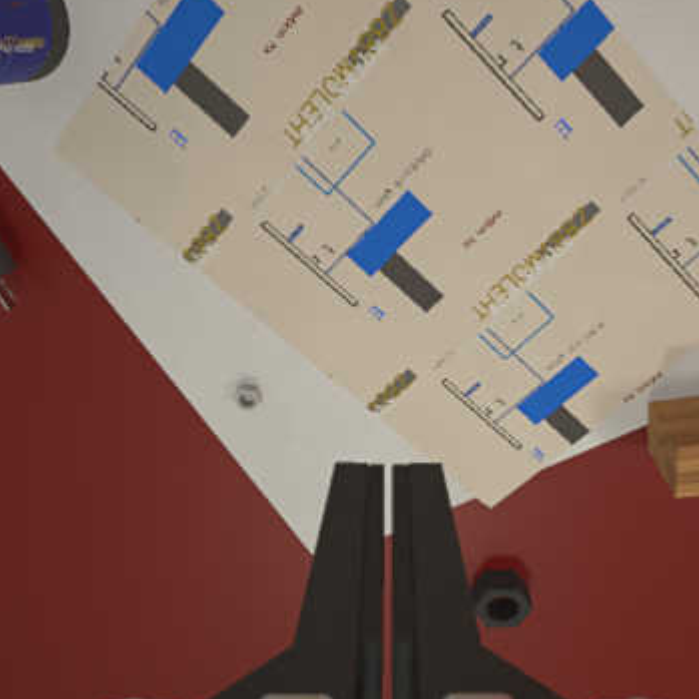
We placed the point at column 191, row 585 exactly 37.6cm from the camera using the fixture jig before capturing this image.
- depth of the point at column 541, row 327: 28.7cm.
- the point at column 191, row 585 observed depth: 37.6cm.
